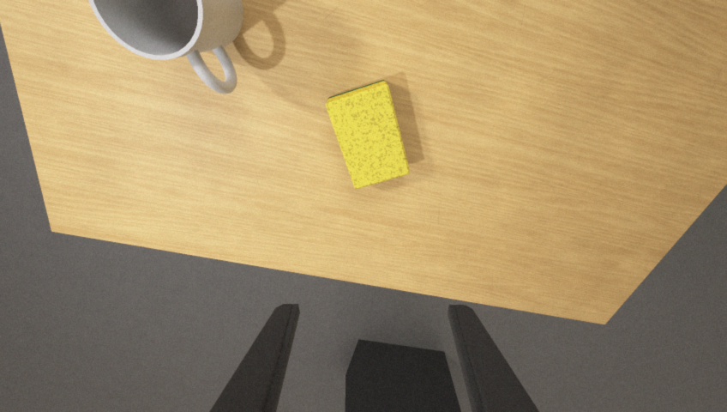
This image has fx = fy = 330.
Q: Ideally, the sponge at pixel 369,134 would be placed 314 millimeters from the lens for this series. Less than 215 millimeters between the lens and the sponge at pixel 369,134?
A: No
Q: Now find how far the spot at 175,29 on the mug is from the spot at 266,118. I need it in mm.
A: 110 millimeters
